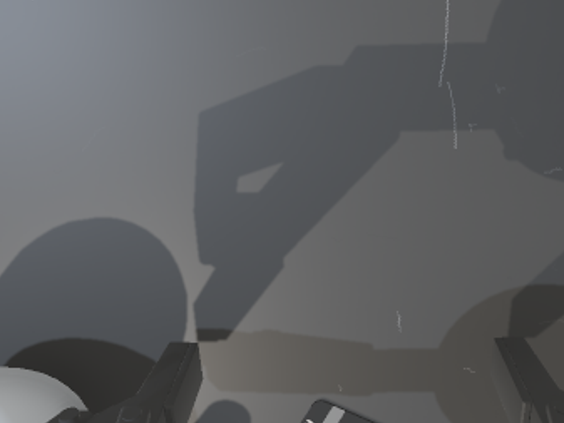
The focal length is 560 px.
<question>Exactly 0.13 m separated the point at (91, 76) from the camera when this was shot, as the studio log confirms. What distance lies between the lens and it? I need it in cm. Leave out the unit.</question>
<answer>13</answer>
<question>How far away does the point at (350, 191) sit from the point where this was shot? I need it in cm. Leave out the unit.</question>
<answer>13.3</answer>
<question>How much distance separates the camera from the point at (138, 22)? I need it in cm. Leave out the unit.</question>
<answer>12.5</answer>
